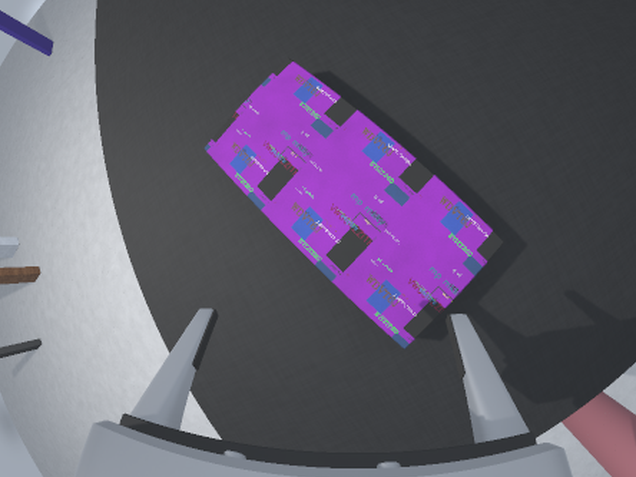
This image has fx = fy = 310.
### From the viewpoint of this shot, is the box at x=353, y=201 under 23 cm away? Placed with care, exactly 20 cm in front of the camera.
Yes.

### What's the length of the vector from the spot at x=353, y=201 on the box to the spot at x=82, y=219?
The distance from the spot at x=353, y=201 on the box to the spot at x=82, y=219 is 175.8 cm.

